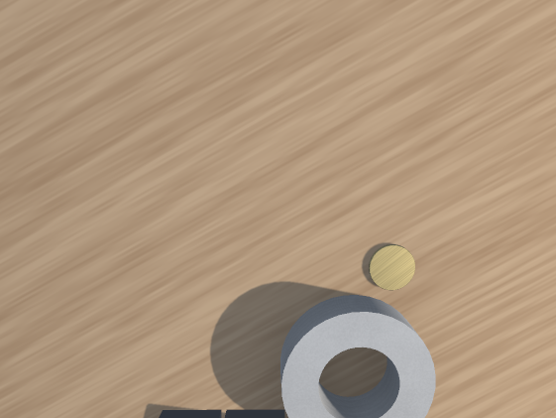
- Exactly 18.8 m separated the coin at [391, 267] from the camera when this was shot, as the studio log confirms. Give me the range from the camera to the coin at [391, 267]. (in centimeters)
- I think there's been a mix-up: it looks like 18.8 centimeters, not 18.8 m.
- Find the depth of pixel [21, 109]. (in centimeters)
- 17.7 centimeters
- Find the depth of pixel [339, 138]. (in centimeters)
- 18.1 centimeters
